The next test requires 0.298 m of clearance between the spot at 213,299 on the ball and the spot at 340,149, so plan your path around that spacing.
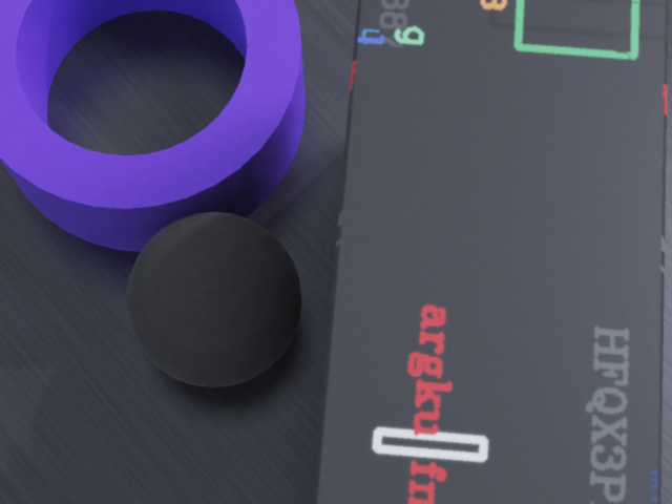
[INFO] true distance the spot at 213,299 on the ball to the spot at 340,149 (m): 0.098
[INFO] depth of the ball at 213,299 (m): 0.398
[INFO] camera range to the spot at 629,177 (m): 0.255
